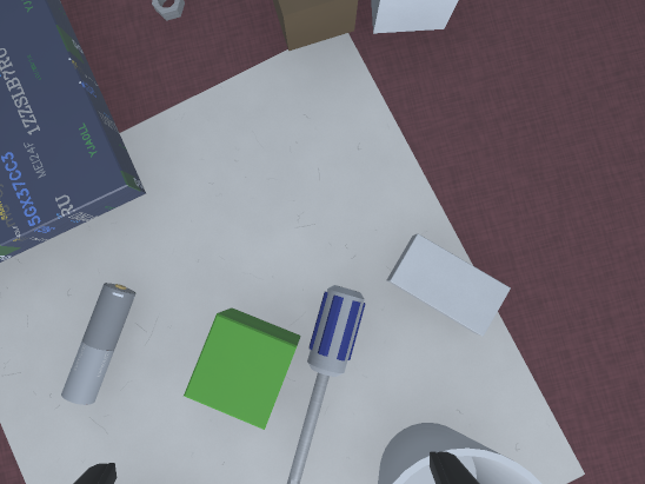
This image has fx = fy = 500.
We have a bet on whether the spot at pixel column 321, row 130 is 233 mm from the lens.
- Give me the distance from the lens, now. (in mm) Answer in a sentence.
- Measured from the camera, the spot at pixel column 321, row 130 is 297 mm away.
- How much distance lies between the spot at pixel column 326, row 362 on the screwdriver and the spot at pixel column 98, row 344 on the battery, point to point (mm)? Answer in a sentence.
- The 3D distance between the spot at pixel column 326, row 362 on the screwdriver and the spot at pixel column 98, row 344 on the battery comes to 125 mm.
